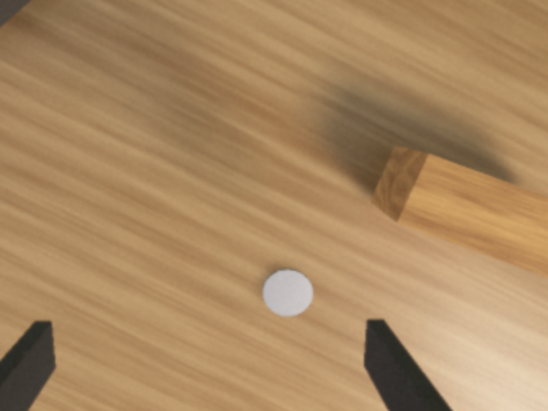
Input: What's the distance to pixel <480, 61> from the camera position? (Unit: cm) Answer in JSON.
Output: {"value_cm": 18}
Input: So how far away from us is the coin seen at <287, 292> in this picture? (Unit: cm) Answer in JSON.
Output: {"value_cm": 19.8}
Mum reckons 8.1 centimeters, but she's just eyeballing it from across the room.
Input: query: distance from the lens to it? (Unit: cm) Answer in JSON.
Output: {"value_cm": 19.8}
